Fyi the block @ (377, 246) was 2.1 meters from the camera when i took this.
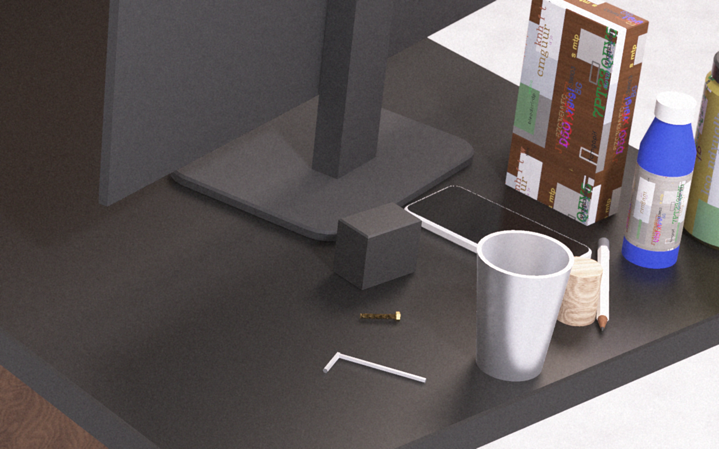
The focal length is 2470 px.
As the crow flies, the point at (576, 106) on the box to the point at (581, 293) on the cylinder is 0.22 meters.
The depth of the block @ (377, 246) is 2.1 meters.
